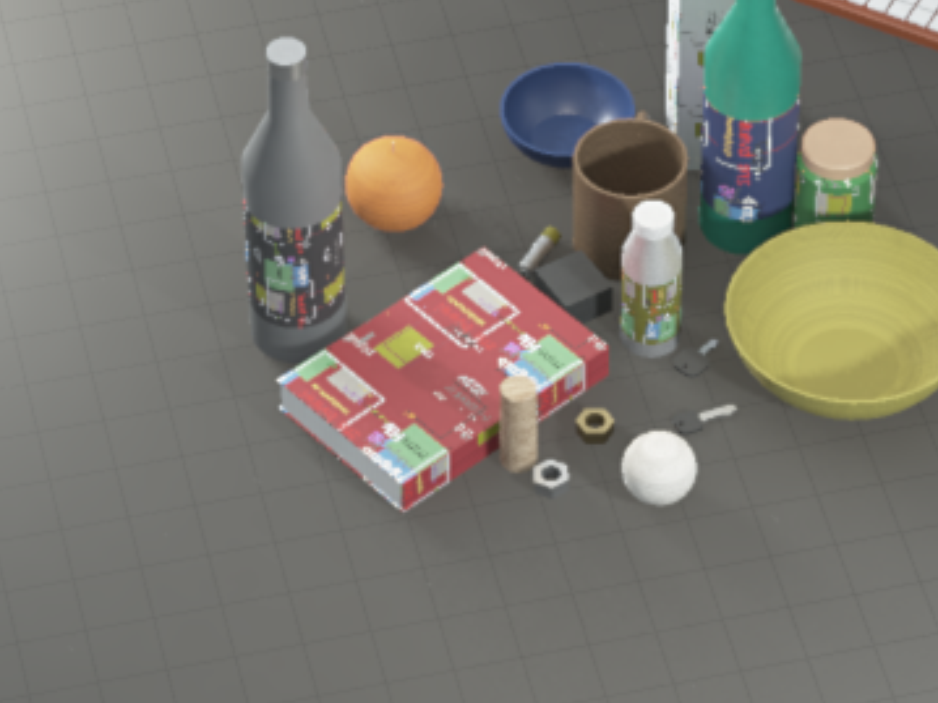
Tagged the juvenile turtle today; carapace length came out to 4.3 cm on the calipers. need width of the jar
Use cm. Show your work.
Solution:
Distance ≈ 408.2 cm
Endpoints: (798, 173), (873, 173)
Size in the image = 873 - 798 = 75 px
Focal length ≈ 5150 px
Actual size = distance · size in the image / focal length = 408.2 · 75 / 5150 = 5.9 cm
